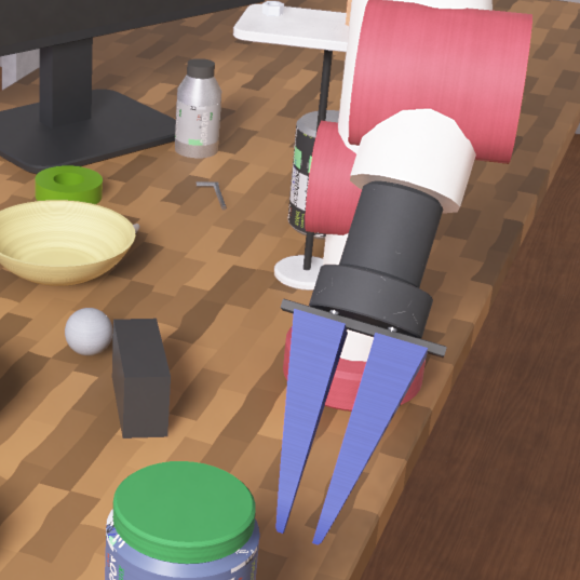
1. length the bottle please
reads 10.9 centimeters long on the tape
10.9 centimeters
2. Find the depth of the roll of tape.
146.6 centimeters
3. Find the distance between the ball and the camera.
117.5 centimeters
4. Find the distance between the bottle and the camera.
156.7 centimeters
